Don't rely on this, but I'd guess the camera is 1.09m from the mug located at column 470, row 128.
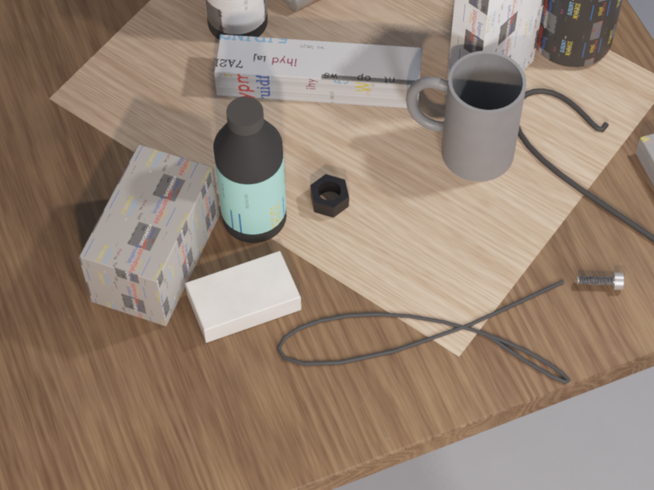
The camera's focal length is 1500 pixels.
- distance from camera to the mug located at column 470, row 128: 1.29m
